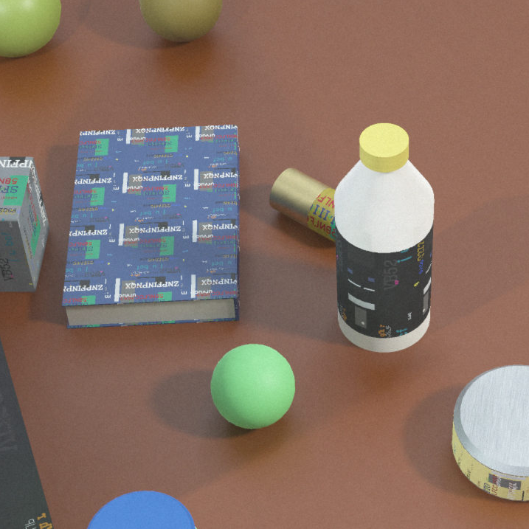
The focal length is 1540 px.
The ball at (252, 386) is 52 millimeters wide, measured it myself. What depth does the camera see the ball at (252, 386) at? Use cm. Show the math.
True size = 5.2 cm (from the question)
Endpoints: (211, 386), (294, 386)
Size in pixels = 294 − 211 = 83 px
Depth = focal length × true size ÷ size in pixels = 1540 × 5.2 ÷ 83 = 96.5 cm
